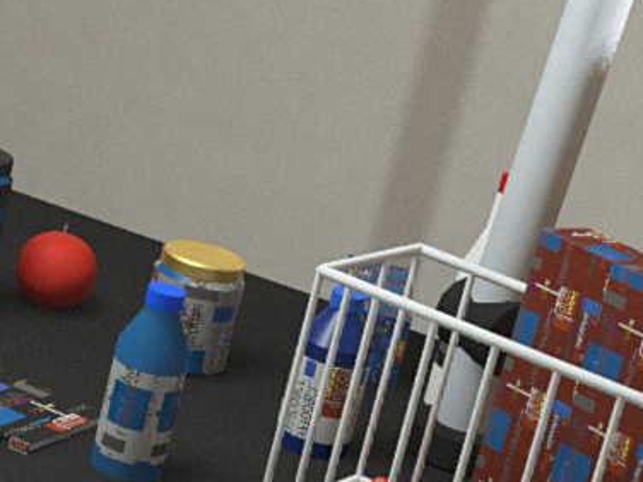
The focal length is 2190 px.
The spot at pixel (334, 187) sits 4.99 m from the camera.
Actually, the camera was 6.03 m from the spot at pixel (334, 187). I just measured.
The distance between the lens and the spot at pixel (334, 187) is 6.03 m.
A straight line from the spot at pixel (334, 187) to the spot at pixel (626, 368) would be 4.15 m long.
